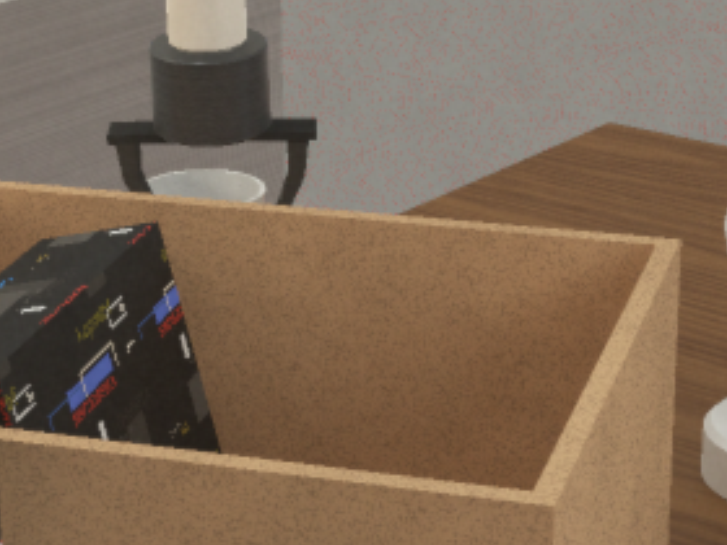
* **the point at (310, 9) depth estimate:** 5.926 meters
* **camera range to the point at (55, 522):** 0.934 meters
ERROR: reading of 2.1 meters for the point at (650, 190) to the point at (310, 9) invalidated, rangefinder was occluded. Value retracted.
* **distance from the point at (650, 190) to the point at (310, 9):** 4.243 meters
